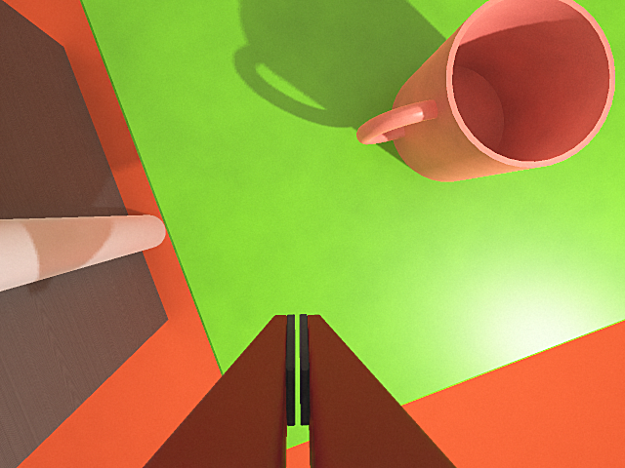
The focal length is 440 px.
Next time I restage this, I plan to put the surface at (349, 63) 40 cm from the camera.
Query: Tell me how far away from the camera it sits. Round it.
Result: roughly 31 cm
